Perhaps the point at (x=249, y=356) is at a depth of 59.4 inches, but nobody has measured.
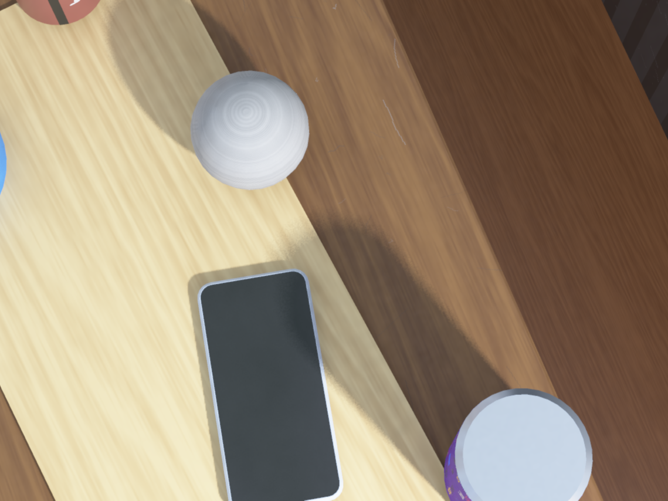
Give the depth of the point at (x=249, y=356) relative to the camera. About 38.3 inches
